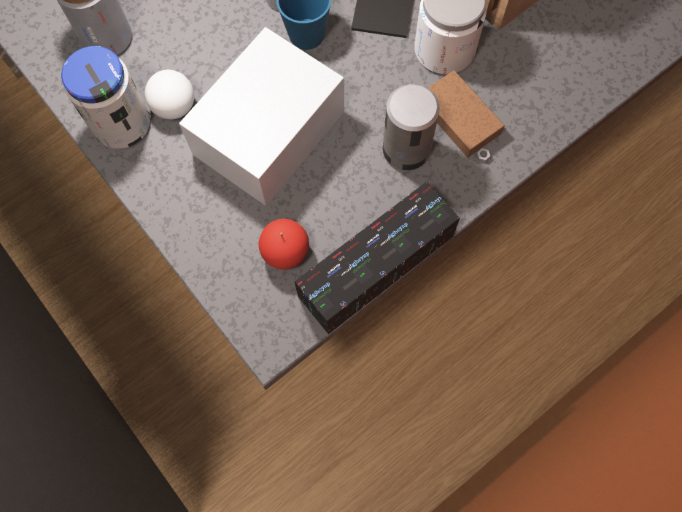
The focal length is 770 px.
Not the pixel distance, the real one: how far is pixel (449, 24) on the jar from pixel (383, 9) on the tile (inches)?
7 inches.
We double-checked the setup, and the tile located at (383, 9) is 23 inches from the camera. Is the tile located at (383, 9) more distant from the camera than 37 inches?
No.
